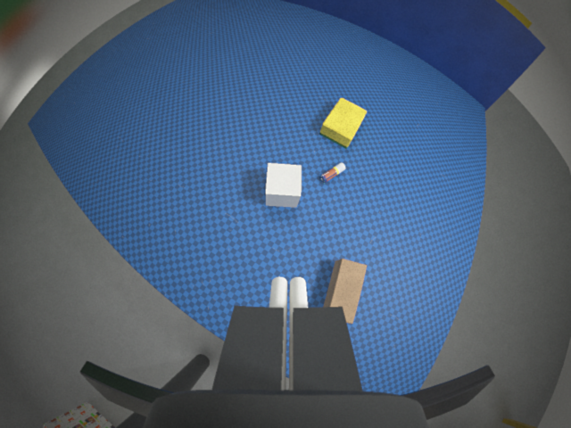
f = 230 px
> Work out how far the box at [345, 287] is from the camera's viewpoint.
307mm.
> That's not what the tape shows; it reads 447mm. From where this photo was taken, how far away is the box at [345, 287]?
447mm.
